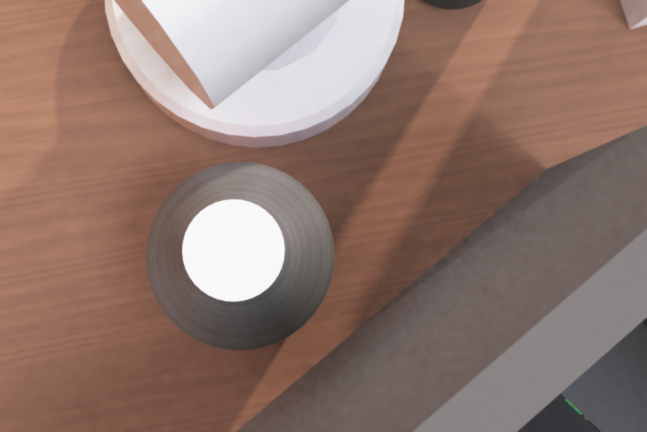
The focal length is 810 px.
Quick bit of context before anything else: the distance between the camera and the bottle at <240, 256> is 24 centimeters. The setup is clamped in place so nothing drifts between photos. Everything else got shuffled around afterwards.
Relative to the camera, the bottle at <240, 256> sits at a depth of 24 centimeters.
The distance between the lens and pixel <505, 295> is 21 centimeters.
